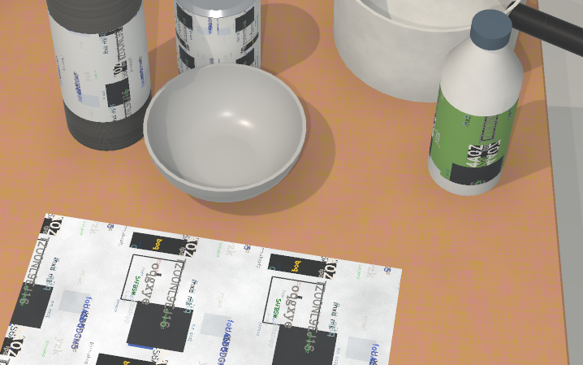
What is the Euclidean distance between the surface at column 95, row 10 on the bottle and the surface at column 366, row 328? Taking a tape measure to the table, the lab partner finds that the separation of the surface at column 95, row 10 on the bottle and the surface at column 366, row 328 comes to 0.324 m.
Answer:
0.324 m
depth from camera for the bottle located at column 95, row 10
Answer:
1.09 m
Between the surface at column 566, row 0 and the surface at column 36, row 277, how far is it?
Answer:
1.377 m
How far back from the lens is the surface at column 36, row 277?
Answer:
1.156 m
